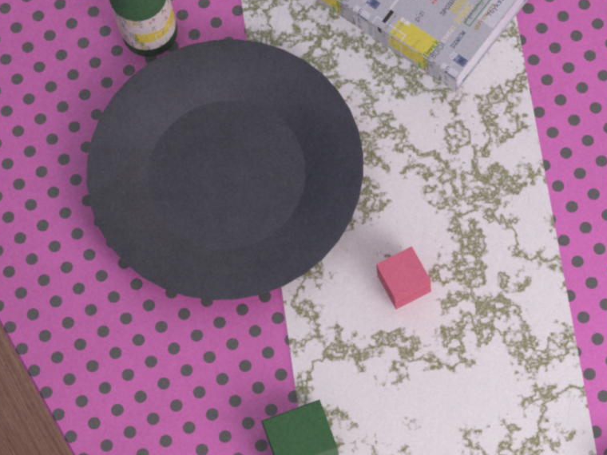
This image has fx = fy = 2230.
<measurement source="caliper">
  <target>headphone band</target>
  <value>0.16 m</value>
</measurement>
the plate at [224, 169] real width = 0.22 m
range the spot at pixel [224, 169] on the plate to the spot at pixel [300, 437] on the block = 0.24 m
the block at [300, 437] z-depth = 1.73 m
